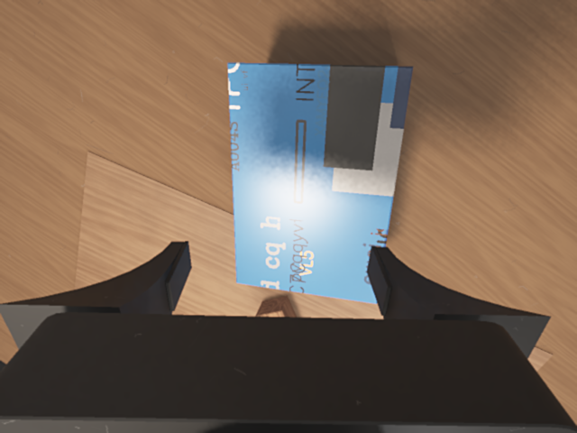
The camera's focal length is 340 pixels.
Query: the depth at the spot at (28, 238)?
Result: I'd say 38.8 cm.
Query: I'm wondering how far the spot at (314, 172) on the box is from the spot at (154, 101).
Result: It comes to 17.6 cm.
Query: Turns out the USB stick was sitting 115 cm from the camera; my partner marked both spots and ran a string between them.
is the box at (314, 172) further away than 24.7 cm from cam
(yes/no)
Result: No
